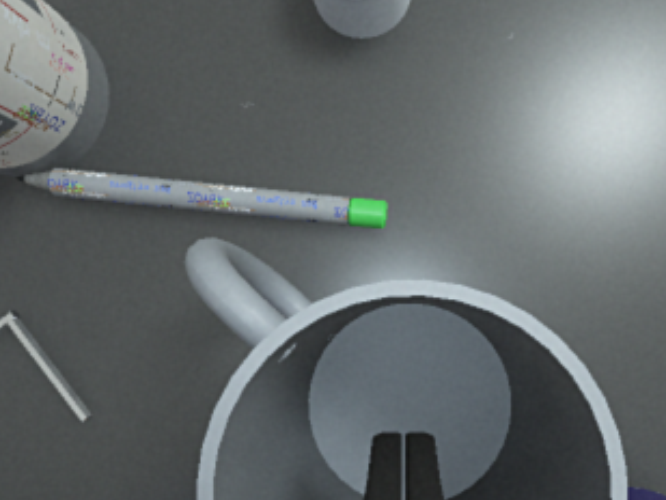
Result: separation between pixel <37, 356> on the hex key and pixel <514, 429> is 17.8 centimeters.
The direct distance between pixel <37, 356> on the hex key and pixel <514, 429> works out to 17.8 centimeters.
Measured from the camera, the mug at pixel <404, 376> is 20.7 centimeters away.
